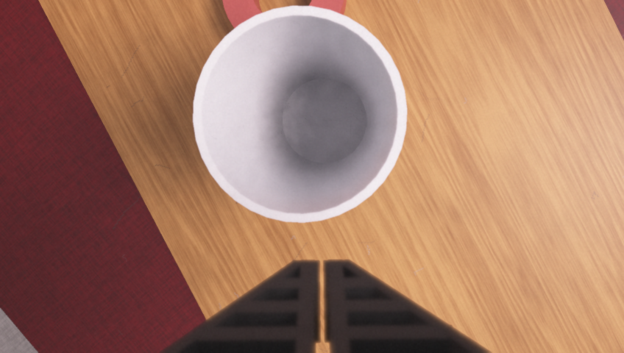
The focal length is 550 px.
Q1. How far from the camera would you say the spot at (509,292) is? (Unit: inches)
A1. 11.7 in.

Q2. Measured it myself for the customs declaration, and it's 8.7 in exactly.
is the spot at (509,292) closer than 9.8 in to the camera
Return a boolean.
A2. True

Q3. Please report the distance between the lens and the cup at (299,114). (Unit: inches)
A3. 8.7 in.

